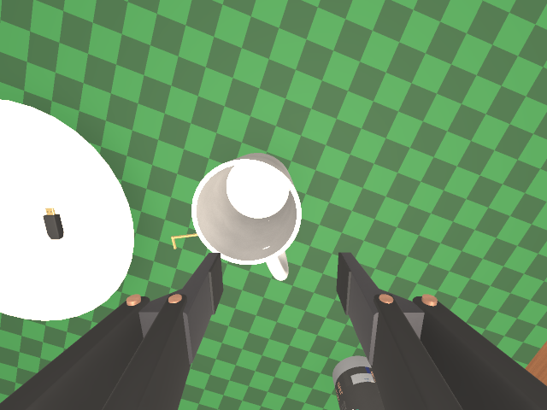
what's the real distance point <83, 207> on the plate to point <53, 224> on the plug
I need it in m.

~0.033 metres

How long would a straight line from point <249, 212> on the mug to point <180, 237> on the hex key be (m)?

~0.081 metres

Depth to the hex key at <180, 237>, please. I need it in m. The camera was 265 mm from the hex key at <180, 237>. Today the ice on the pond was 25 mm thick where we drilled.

0.265 metres

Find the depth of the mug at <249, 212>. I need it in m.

~0.256 metres

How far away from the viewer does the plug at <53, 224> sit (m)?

~0.254 metres

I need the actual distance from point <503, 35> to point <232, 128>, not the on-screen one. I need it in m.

~0.257 metres

